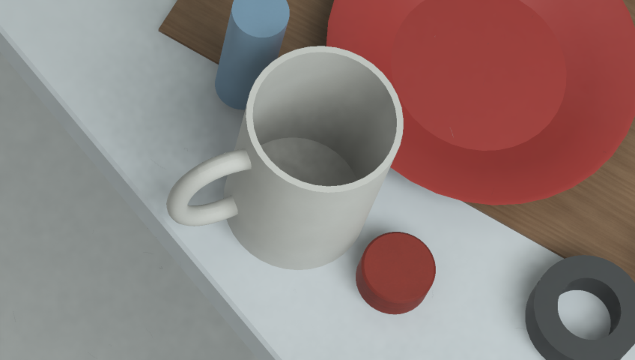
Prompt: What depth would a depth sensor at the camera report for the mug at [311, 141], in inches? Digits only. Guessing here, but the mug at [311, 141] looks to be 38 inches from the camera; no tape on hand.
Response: 42.3

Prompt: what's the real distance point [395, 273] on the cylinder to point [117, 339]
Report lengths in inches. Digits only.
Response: 36

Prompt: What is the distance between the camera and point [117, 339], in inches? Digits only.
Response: 75.6

